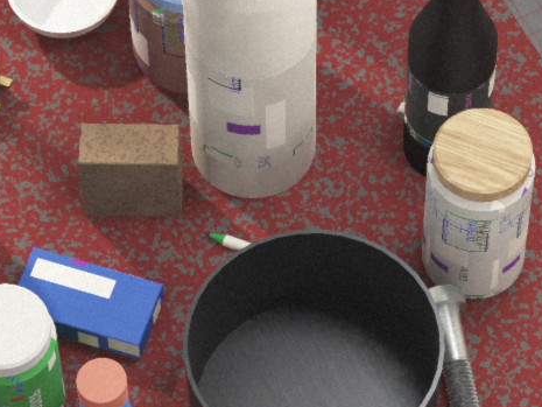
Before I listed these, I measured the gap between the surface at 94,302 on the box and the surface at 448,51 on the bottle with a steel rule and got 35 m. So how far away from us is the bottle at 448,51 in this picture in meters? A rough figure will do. 2.1 m
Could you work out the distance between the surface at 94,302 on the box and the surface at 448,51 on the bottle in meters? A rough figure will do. Roughly 0.3 m. The 35 m figure must have the wrong number or unit.
